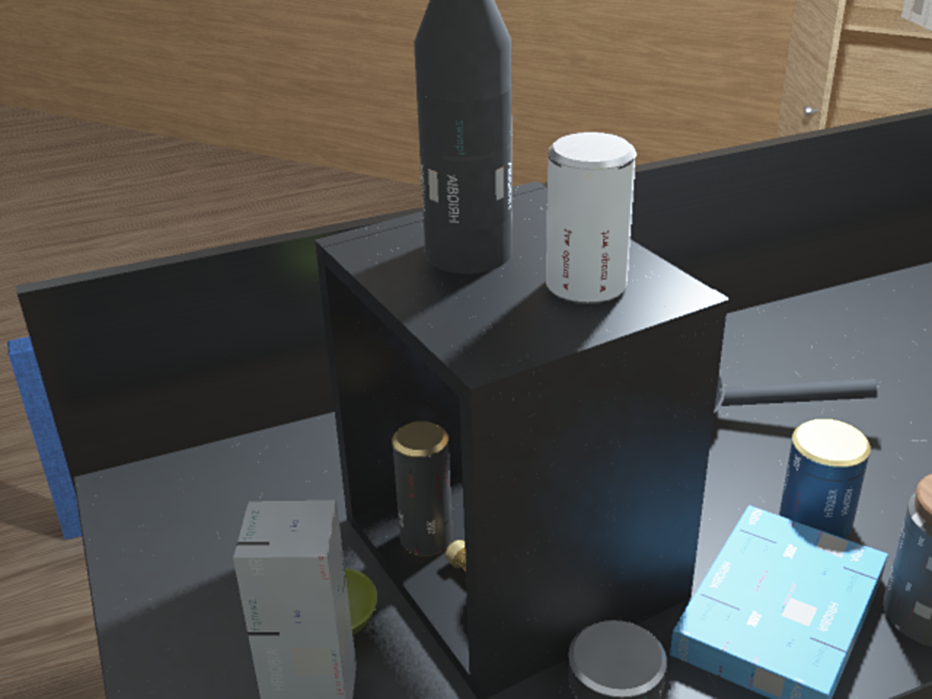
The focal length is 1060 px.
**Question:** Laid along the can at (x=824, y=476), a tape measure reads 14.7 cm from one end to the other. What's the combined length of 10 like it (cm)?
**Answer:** 147 cm.

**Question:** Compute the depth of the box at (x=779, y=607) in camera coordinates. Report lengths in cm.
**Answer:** 131.1 cm.

